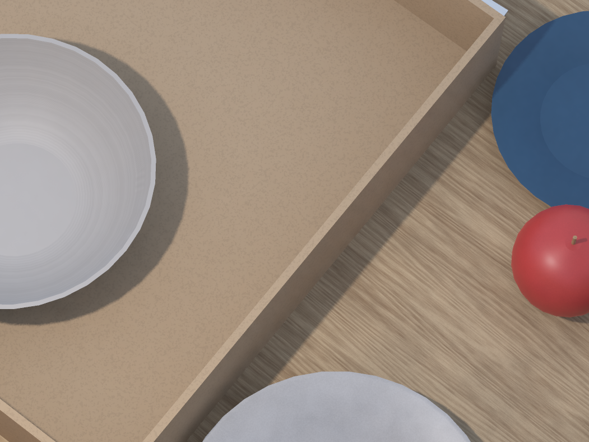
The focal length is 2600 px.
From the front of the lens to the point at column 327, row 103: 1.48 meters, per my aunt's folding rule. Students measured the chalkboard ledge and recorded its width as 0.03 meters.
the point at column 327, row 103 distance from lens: 1.48 meters.
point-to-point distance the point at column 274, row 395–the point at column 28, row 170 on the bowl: 0.19 meters.
